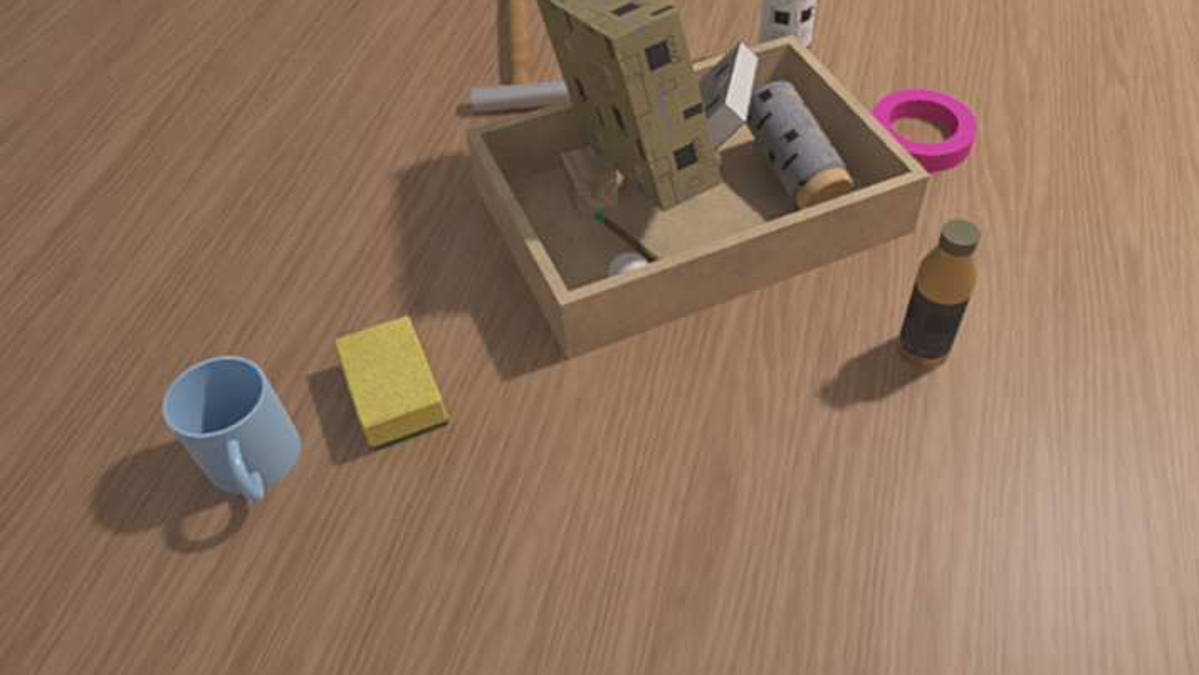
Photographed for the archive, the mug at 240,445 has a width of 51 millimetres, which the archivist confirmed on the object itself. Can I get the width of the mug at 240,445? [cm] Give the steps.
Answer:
Real size = 5.1 cm (your figure)
There's nothing to calculate: the width is 5.1 cm.
